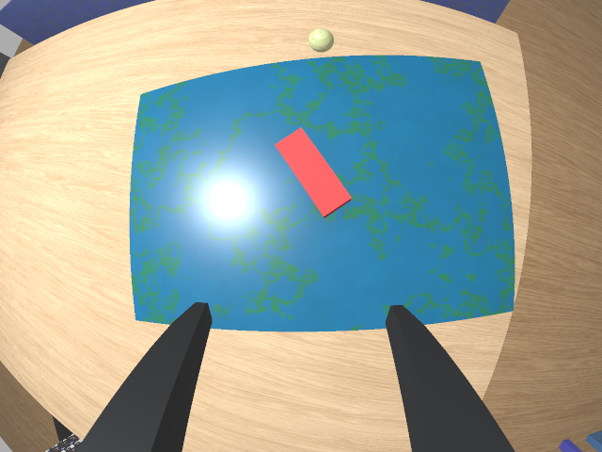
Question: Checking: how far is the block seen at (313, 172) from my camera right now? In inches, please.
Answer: 14.1

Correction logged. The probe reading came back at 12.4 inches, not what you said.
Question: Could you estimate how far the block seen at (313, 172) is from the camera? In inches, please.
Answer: 12.4

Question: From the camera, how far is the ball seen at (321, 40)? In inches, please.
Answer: 12.4

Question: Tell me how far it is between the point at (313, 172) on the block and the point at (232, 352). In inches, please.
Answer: 9.9

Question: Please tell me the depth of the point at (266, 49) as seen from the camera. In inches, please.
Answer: 14

